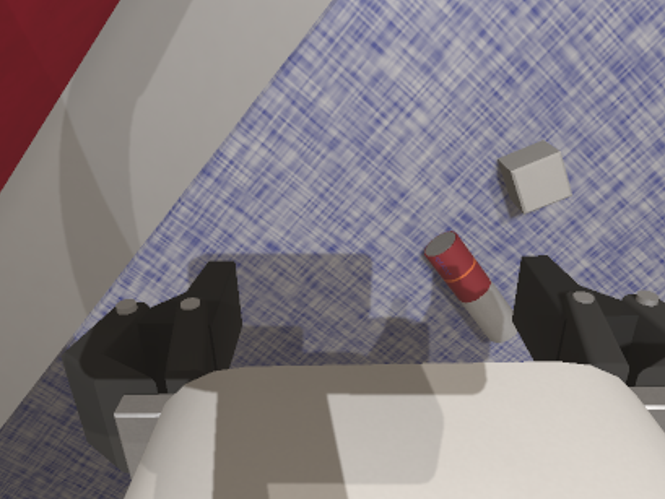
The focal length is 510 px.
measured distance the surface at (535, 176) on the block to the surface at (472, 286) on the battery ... 6.8 cm
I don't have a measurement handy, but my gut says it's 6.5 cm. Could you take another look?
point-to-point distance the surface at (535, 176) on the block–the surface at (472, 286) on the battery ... 6.8 cm
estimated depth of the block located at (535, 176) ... 24.3 cm
